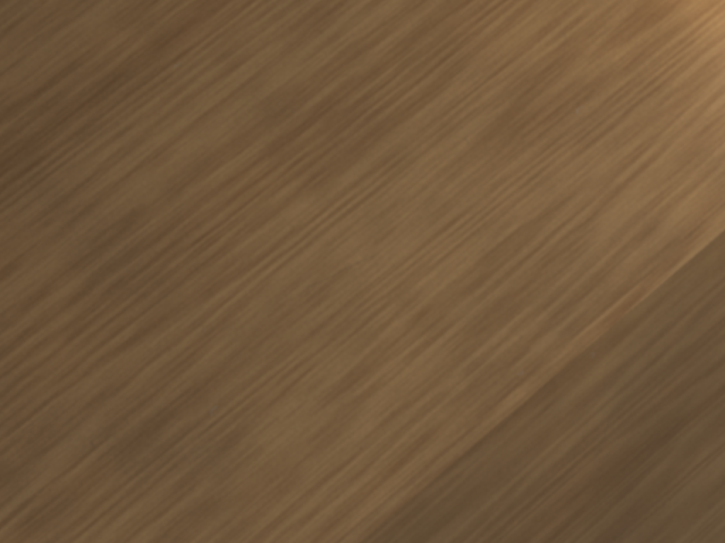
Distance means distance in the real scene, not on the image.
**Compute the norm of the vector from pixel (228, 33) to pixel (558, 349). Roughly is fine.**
13 centimeters

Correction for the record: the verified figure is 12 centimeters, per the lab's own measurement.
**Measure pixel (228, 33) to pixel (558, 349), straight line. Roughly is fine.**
12 centimeters

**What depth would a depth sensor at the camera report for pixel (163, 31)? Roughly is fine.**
93 centimeters

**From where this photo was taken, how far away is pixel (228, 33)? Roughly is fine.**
92 centimeters

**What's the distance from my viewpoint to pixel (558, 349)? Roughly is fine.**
88 centimeters

